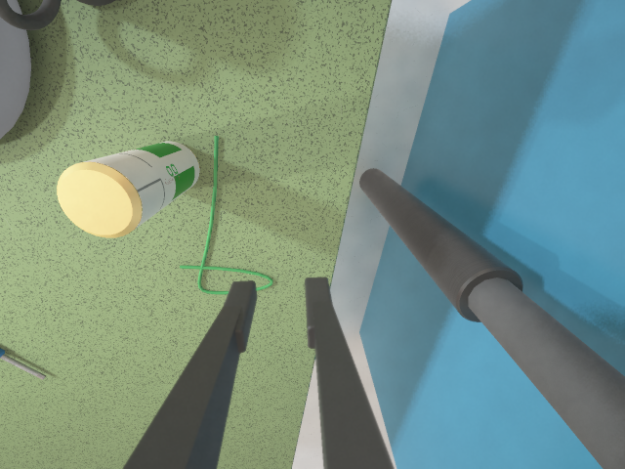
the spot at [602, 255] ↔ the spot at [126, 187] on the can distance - 19.8 inches
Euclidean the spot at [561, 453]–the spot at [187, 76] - 24.6 inches
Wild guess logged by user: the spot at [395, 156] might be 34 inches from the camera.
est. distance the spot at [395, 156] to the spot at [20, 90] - 34.8 inches
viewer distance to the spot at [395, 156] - 37.2 inches
